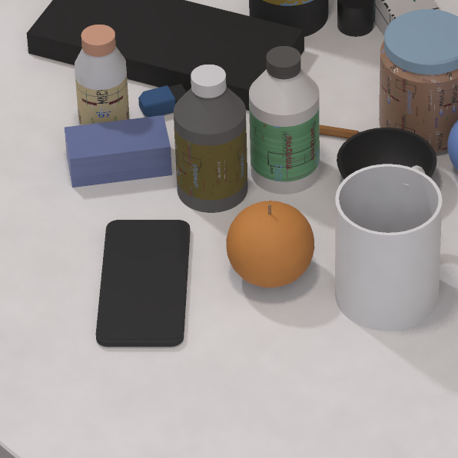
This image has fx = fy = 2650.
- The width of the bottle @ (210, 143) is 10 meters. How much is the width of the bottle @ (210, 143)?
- That 10 meters doesn't fit this picture. I'd estimate 0.06 meters.
